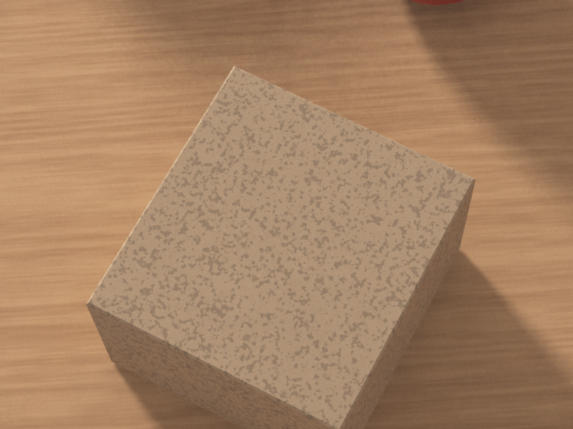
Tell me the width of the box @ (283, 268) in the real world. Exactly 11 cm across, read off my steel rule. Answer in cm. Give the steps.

Actual size ≈ 11.0 cm (from the question)
No estimate is needed, so the answer is 11.0 cm.
